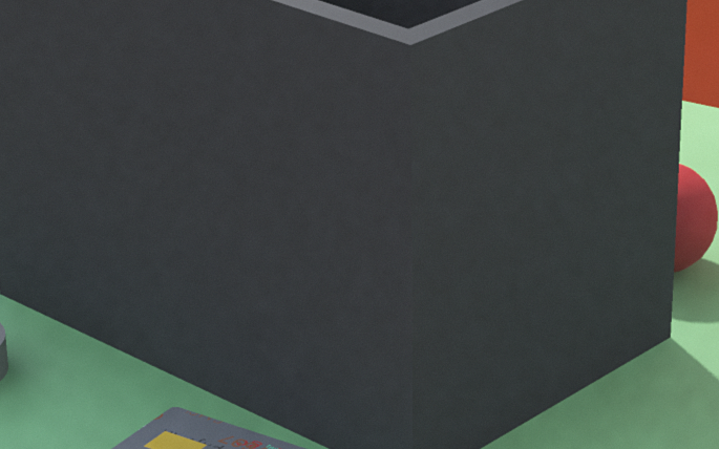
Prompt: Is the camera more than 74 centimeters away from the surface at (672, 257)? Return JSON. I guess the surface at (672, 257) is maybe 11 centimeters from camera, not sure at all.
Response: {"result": true}

